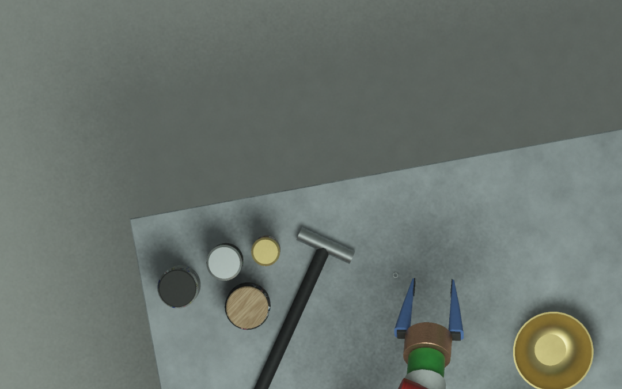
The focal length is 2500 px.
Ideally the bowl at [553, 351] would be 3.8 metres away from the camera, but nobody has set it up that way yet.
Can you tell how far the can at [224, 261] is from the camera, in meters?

4.6 metres

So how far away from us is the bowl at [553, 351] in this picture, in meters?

4.72 metres

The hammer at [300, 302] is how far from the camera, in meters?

4.7 metres

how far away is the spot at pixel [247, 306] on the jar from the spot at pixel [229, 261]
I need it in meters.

0.09 metres

